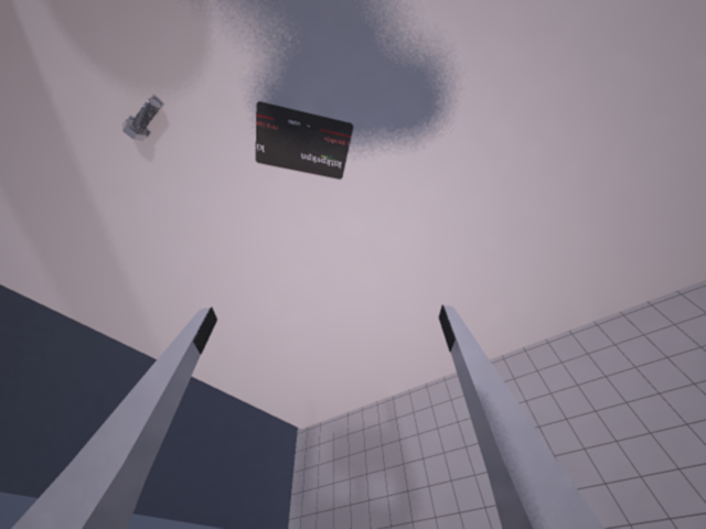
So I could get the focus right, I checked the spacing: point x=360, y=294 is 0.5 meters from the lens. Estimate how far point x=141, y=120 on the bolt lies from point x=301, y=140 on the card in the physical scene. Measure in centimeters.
approx. 16.6 centimeters
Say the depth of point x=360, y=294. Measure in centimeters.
50 centimeters
